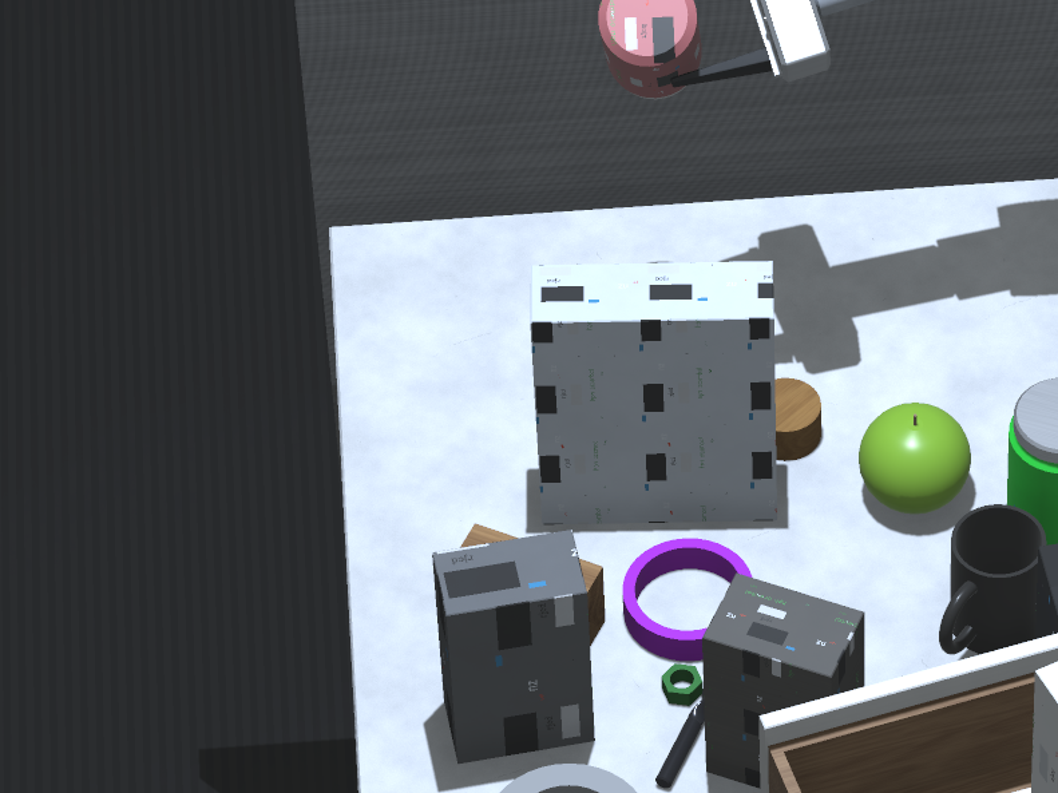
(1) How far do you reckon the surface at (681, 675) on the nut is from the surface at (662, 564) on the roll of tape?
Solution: 0.1 meters
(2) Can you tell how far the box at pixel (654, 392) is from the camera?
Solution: 4.55 meters
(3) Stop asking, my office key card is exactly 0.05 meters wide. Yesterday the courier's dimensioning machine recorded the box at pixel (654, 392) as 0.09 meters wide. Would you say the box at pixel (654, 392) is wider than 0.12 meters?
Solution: no
